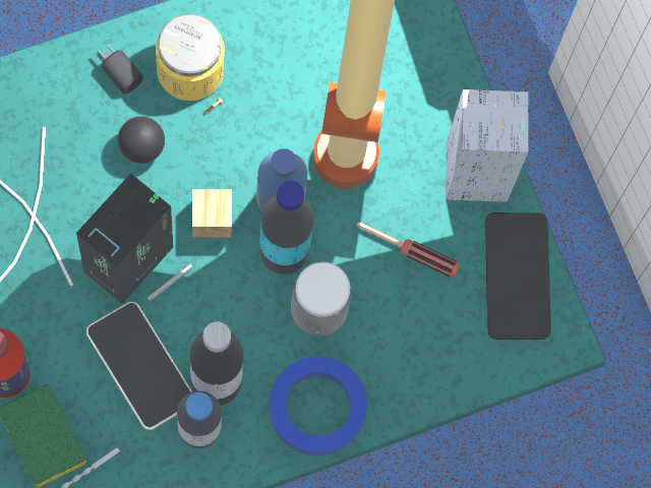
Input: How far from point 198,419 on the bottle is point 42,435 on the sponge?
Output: 0.2 metres.
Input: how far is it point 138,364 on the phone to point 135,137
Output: 0.27 metres.
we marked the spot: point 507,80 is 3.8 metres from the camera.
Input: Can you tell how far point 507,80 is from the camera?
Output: 3.8 metres.
